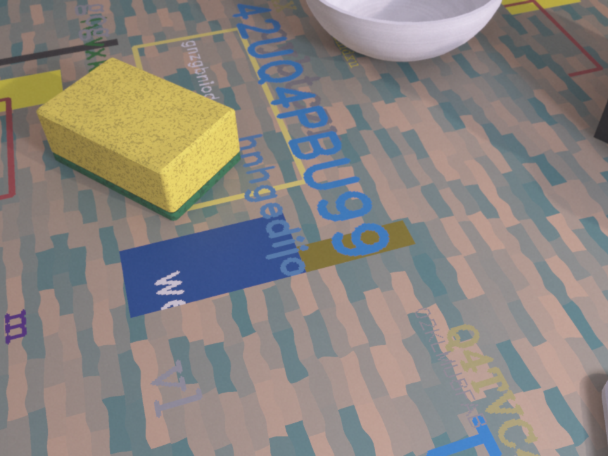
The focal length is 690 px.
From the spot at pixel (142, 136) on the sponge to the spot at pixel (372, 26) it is 15.7 centimetres.
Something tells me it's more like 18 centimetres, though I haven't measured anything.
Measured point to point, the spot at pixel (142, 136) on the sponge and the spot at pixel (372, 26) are 15.7 centimetres apart.
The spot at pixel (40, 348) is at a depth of 33.1 centimetres.
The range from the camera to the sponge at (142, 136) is 37.2 centimetres.
